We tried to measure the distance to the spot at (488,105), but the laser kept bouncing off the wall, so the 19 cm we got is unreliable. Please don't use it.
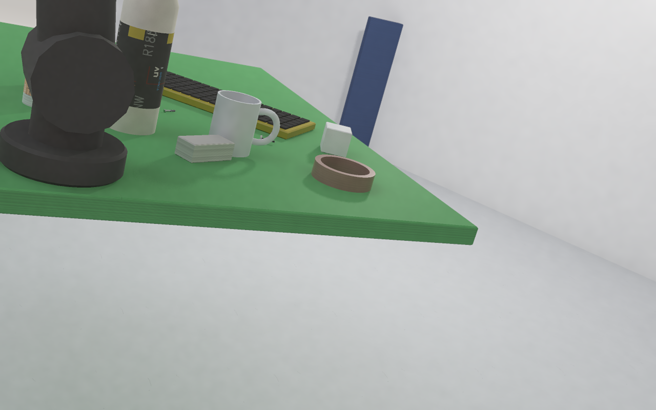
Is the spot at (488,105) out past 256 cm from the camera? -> Yes
